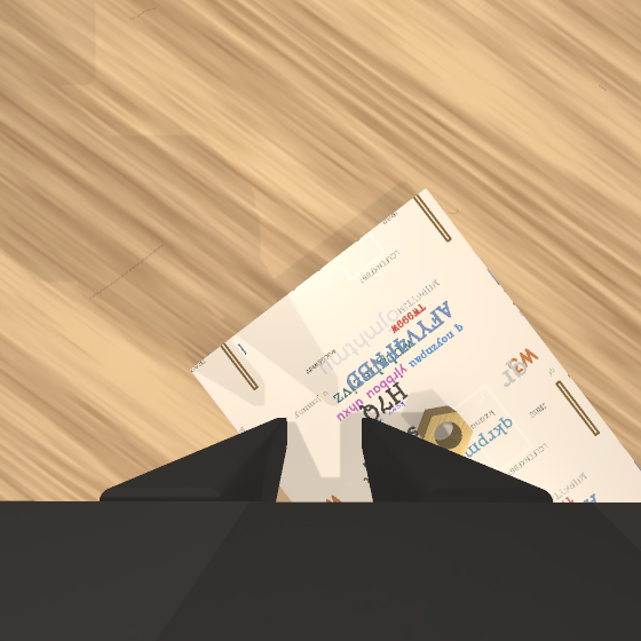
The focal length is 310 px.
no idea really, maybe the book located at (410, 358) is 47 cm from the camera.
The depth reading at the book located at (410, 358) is 15 cm.
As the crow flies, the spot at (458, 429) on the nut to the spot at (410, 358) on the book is 4 cm.
